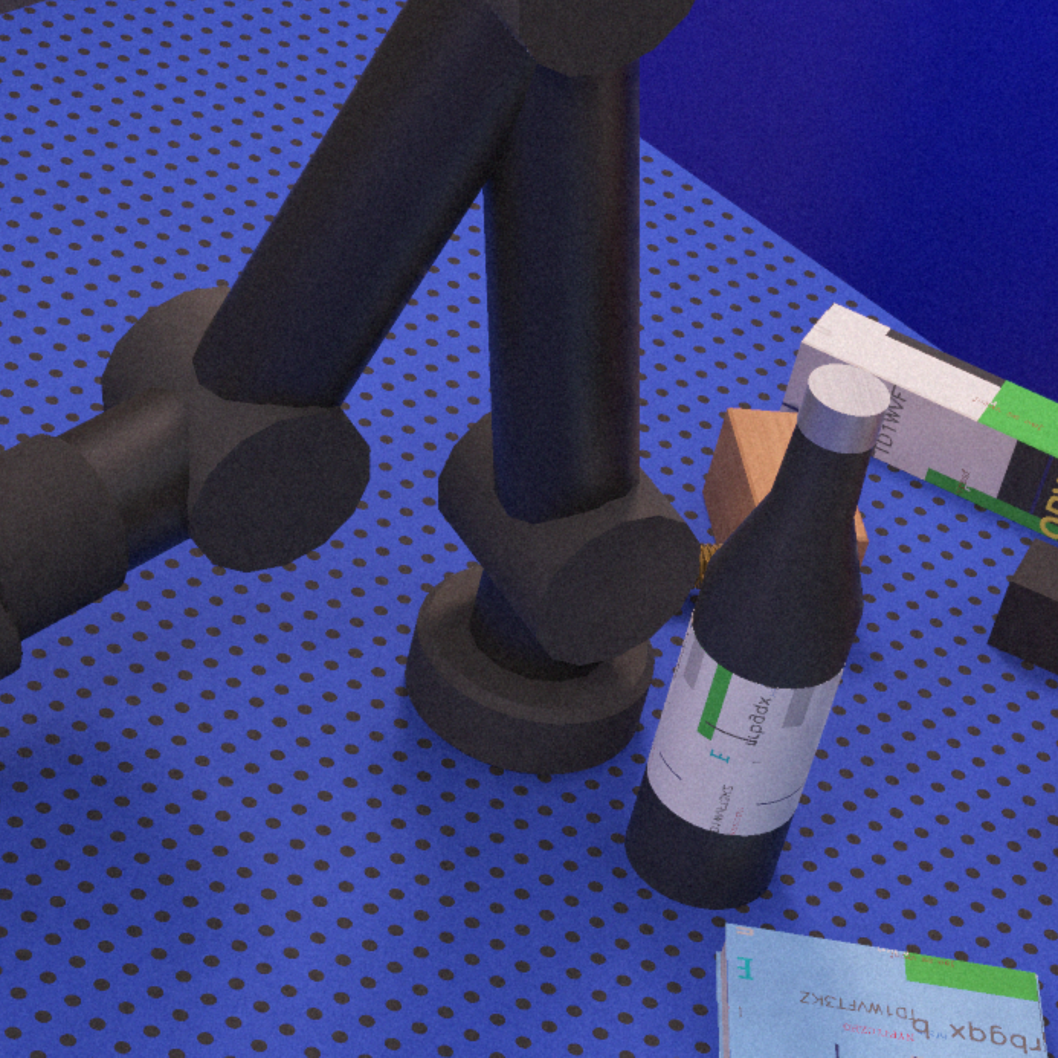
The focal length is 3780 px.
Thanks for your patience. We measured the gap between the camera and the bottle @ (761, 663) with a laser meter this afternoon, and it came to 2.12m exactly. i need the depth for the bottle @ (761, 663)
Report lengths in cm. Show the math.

Distance from the camera = 212.0 cm (given)
No estimate is needed, so the answer is 212.0 cm.
